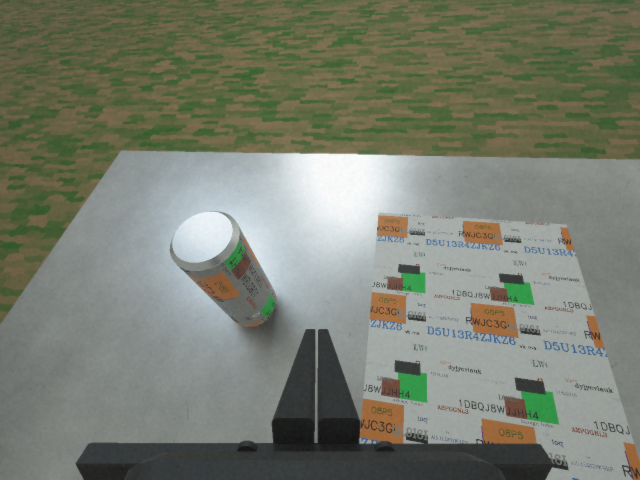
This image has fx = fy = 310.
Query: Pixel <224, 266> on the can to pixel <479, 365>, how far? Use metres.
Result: 0.242
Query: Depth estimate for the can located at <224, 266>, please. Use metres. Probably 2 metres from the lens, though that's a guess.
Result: 0.227
